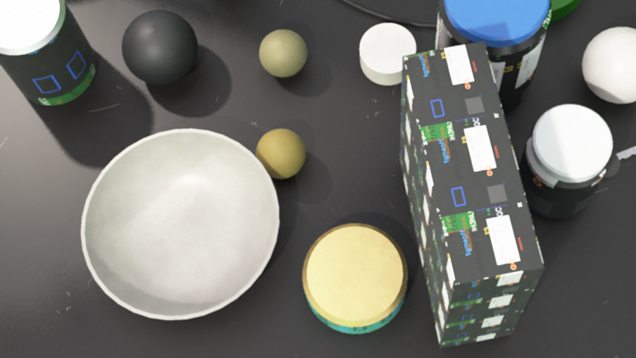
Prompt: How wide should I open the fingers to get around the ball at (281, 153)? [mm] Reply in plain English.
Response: Looks like 39 mm.

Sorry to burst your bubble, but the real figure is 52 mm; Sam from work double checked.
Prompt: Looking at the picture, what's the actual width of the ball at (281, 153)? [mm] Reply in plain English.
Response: 52 mm, as you mentioned.

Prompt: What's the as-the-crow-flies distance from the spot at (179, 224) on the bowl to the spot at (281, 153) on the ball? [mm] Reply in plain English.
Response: Straight line: 146 mm.

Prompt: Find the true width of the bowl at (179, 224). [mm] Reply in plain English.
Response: 216 mm

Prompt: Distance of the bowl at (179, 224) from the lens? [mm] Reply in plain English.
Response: That's 1216 mm.

